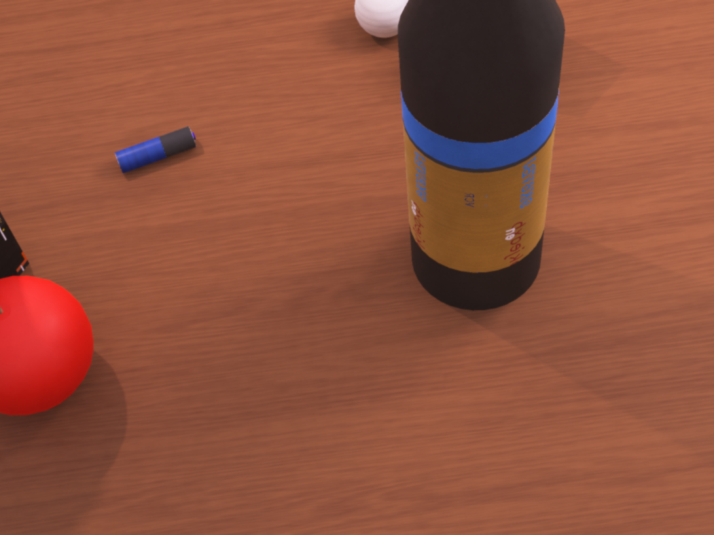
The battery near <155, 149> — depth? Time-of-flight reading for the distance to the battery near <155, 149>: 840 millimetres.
840 millimetres
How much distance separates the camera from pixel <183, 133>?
844 millimetres
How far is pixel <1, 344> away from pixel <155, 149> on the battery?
216 millimetres
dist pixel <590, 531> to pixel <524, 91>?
263 millimetres
